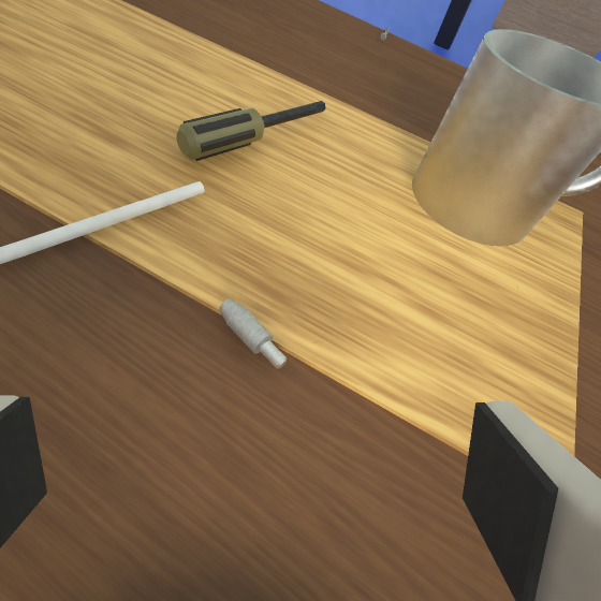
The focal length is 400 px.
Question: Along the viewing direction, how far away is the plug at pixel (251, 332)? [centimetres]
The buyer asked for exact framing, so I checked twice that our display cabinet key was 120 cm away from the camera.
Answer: About 15.1 cm

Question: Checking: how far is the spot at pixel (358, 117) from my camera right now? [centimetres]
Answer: About 29.2 cm

